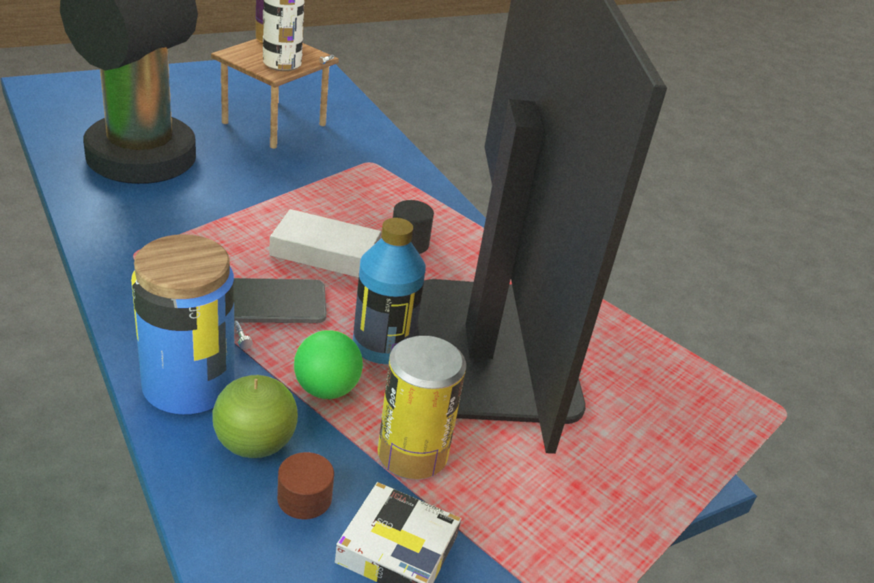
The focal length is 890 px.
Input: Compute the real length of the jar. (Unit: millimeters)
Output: 167mm
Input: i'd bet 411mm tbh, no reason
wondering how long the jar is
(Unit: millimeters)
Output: 167mm
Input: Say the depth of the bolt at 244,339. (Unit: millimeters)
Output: 910mm
